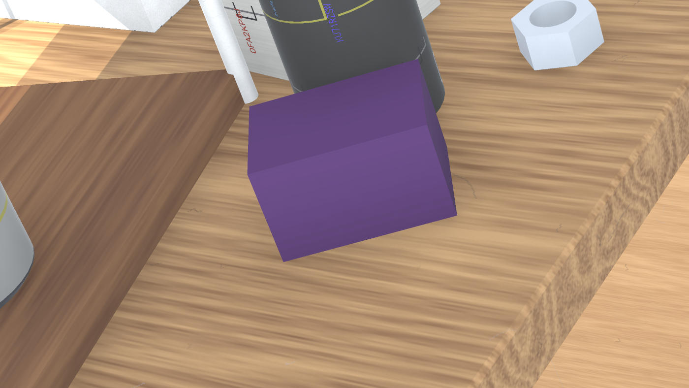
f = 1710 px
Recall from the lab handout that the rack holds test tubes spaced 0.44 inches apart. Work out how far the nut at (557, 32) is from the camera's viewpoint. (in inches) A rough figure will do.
~28 inches
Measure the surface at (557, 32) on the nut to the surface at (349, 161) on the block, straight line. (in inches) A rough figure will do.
~5 inches
